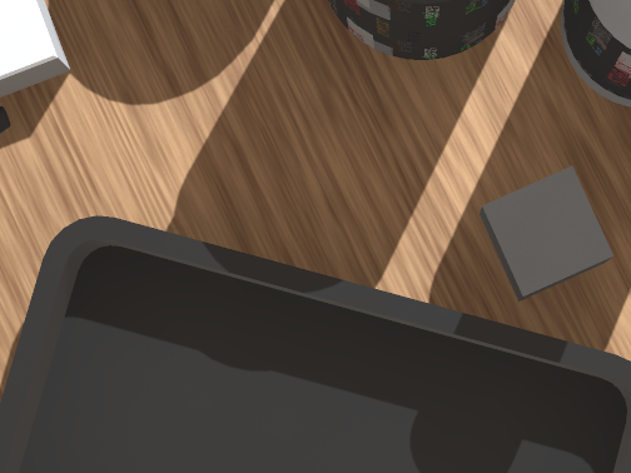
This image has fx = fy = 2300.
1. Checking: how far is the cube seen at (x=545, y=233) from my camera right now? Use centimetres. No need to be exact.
70 centimetres
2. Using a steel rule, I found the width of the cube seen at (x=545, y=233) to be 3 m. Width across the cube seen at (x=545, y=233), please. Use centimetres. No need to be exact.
I think there's been a mix-up: it looks like 3 centimetres, not 3 m.
